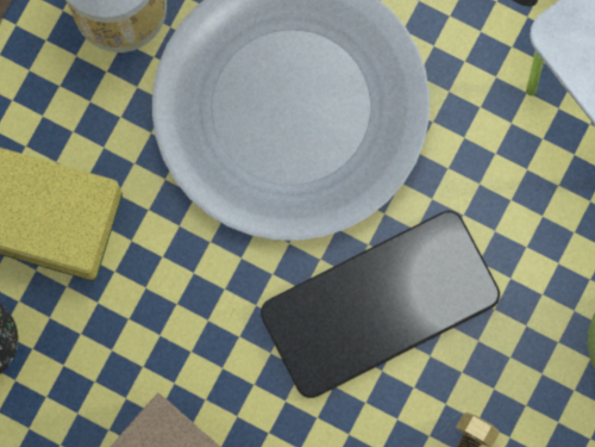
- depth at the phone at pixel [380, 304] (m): 1.88
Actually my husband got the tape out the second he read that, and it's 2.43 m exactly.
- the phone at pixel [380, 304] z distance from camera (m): 2.43
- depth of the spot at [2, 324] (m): 2.34
